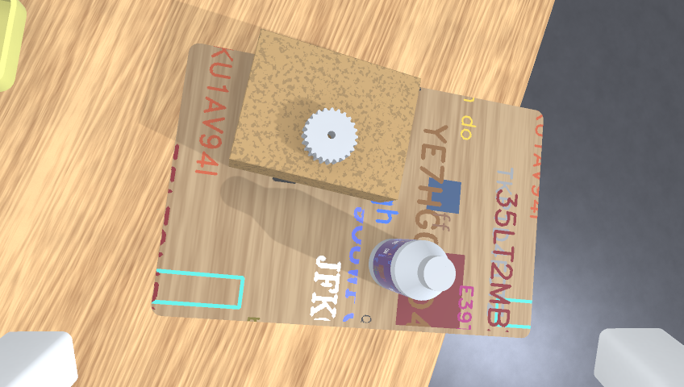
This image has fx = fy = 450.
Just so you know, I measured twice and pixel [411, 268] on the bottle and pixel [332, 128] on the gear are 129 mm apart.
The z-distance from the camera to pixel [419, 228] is 452 mm.
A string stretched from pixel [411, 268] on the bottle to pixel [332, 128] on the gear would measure 129 mm.
